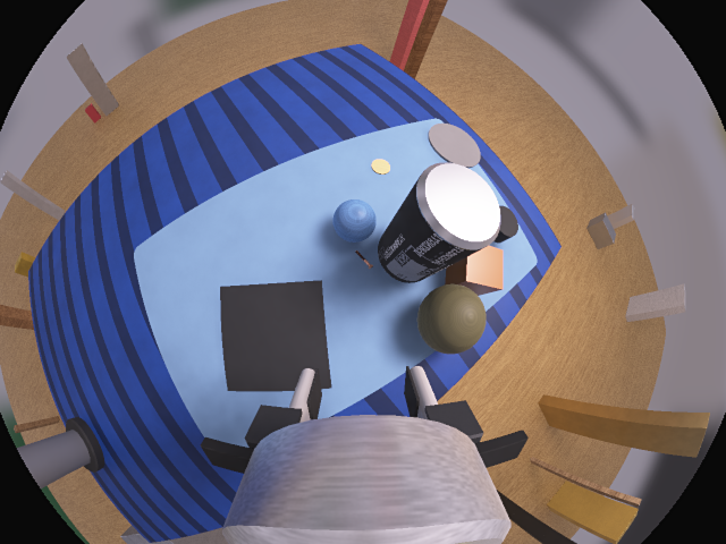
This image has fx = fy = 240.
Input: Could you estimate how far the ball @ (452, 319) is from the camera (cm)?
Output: 18.5
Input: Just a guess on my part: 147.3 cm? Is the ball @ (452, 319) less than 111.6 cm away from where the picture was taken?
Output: Yes.
